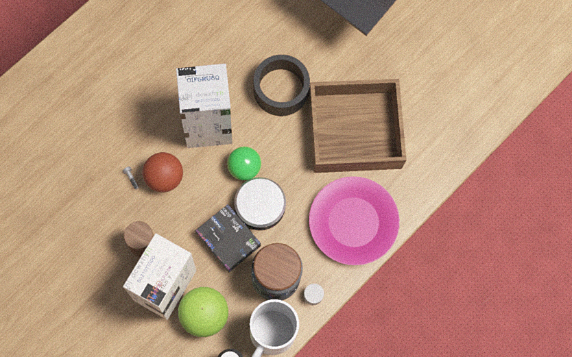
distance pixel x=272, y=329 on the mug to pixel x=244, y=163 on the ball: 0.27m
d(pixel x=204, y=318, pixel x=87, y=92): 0.45m
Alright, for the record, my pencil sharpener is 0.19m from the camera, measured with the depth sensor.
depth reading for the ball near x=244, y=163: 1.71m
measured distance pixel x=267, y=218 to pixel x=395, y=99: 0.3m
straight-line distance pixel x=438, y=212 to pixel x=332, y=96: 0.97m
